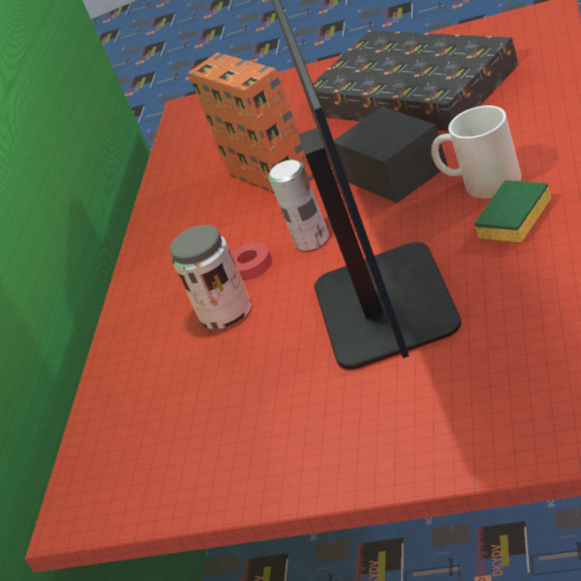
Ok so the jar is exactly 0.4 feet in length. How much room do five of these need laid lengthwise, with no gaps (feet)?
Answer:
It works out to 2 feet.
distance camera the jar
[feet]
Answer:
4.7 feet.
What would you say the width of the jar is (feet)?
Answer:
0.2 feet wide.
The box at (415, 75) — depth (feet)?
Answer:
5.6 feet from the camera.
